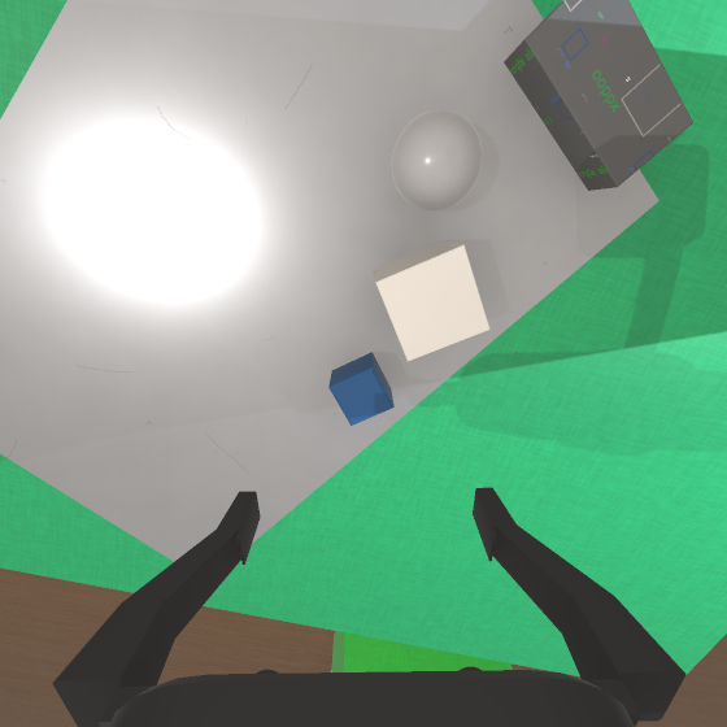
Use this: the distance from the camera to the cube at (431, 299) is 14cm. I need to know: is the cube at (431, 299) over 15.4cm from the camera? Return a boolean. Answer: False
